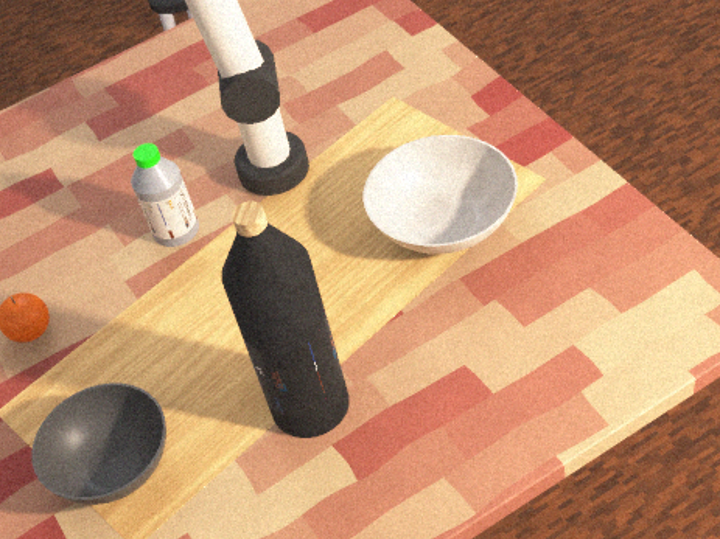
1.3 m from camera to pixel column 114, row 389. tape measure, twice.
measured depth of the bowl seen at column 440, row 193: 1.48 m
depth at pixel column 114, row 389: 1.3 m
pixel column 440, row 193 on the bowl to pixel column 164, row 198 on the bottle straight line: 0.34 m
